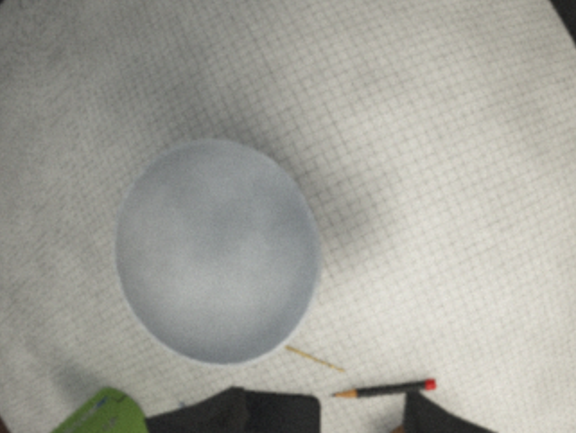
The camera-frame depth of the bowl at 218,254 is 26.9 centimetres.
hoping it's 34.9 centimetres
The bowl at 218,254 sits 26.9 centimetres from the camera.
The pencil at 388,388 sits 24.5 centimetres from the camera.
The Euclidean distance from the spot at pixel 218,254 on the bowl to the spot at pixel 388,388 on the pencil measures 17.8 centimetres.
